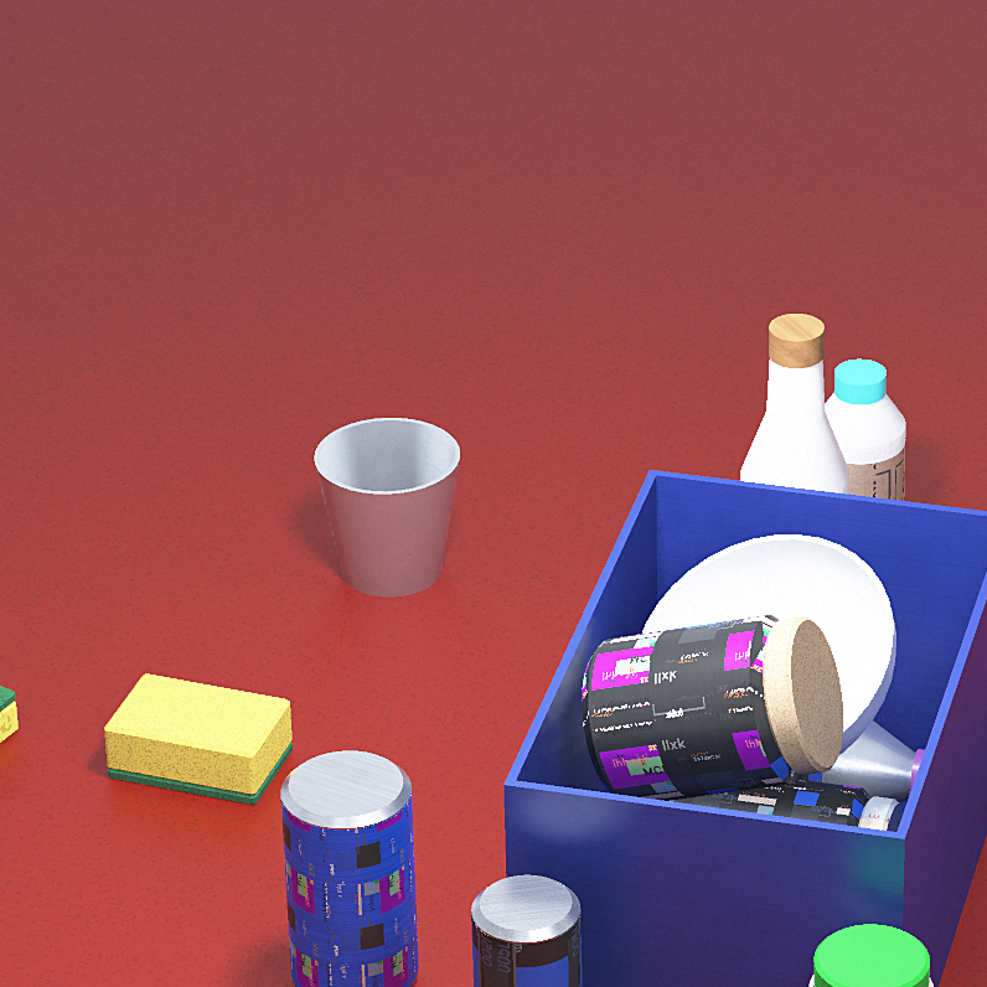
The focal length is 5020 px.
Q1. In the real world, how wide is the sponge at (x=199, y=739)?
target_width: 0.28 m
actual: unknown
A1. 0.06 m

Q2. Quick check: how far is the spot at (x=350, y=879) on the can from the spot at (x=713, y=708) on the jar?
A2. 0.21 m

